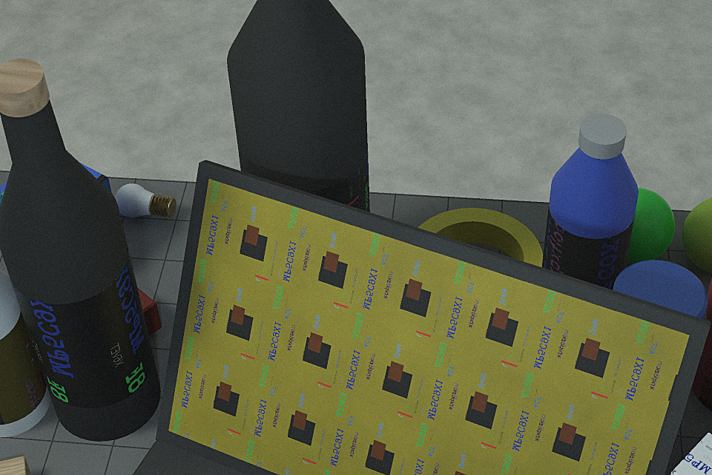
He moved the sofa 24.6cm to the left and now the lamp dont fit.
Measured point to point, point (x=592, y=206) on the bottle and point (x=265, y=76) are 23.6cm apart.
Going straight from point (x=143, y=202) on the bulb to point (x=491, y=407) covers 37.8cm.
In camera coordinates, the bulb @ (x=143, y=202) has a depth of 104.8cm.
